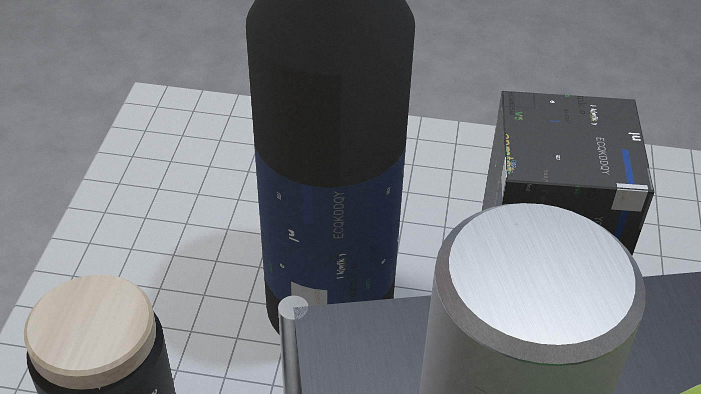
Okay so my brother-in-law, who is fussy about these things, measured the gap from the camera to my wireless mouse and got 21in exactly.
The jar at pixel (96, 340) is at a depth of 17.7in.
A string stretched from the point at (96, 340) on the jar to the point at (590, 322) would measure 10.3in.
